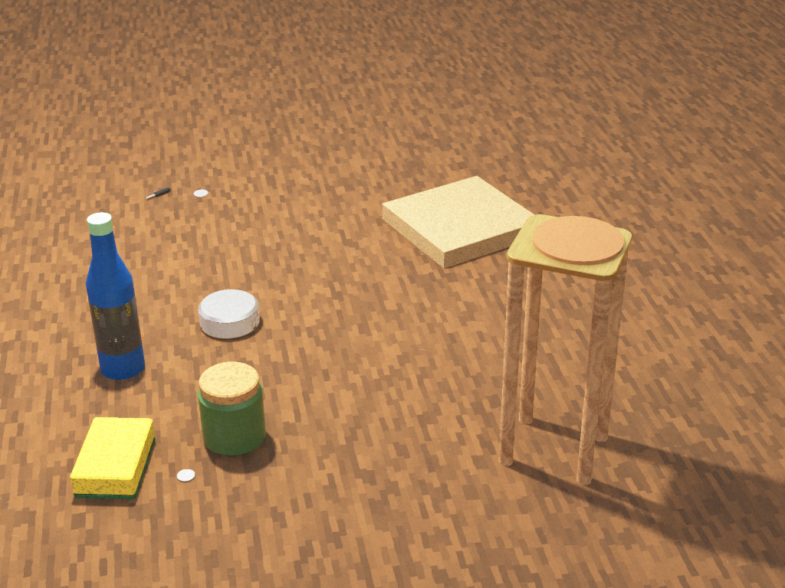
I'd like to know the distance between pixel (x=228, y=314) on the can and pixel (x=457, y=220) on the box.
Close to 0.43 m.
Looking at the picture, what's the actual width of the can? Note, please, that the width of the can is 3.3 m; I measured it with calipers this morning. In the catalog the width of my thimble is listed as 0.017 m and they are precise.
That 3.3 m doesn't fit this picture. I'd estimate 0.08 m.
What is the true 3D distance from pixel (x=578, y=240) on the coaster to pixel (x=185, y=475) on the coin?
Around 0.55 m.
